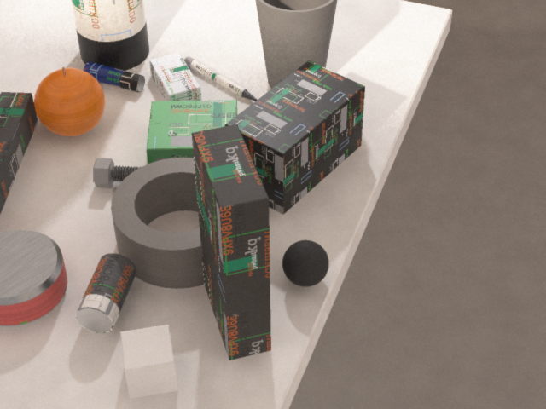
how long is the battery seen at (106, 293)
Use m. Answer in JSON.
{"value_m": 0.07}

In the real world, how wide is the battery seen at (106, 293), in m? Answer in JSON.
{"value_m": 0.03}

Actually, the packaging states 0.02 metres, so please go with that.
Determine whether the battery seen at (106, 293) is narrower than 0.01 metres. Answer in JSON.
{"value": false}

